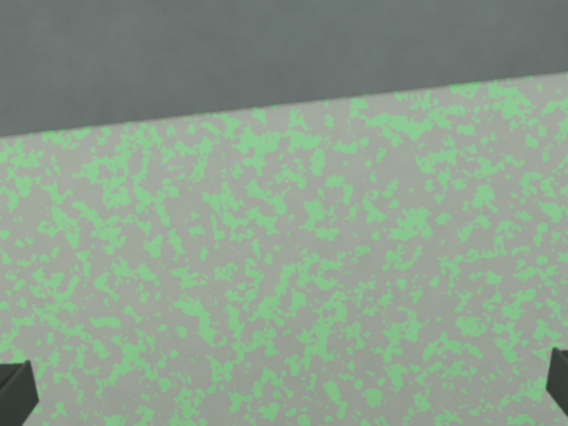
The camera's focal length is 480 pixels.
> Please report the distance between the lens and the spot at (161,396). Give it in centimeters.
16.1
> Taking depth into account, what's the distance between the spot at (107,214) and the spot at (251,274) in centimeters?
5.2
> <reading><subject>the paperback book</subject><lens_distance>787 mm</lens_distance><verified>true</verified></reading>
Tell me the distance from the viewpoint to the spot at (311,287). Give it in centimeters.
15.6
